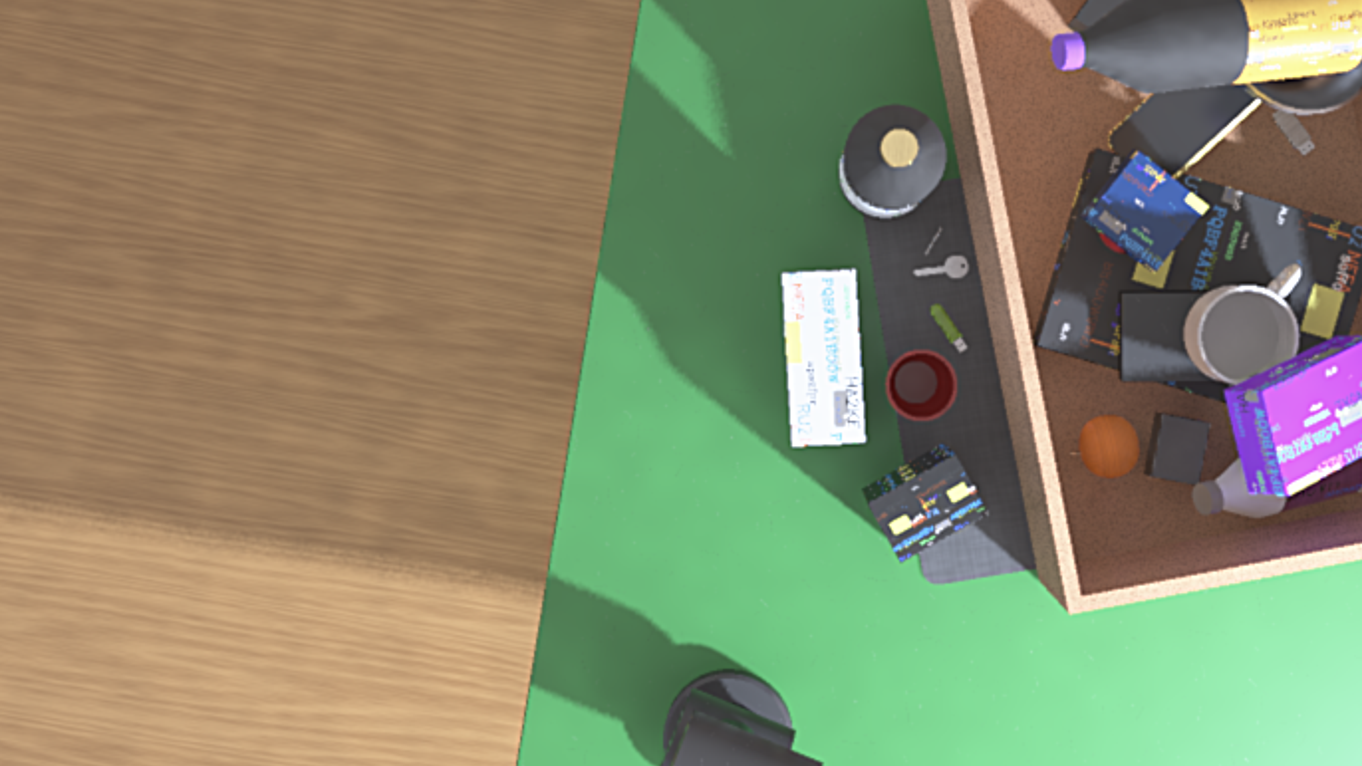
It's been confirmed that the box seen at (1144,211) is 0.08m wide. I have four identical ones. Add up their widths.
0.32m
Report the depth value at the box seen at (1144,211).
approximately 1.78m
